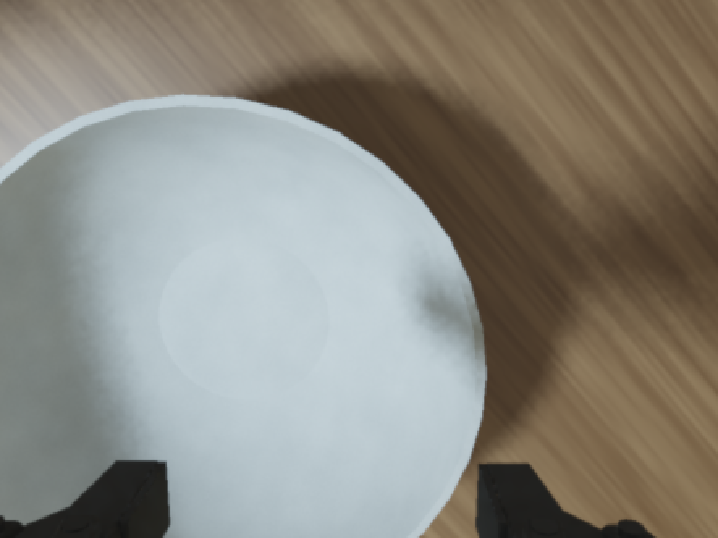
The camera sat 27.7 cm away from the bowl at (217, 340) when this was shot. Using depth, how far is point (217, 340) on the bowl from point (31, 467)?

Roughly 8.4 cm

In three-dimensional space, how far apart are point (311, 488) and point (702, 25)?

Roughly 24.7 cm

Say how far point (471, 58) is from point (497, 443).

Roughly 17.1 cm

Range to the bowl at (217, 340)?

27.7 cm

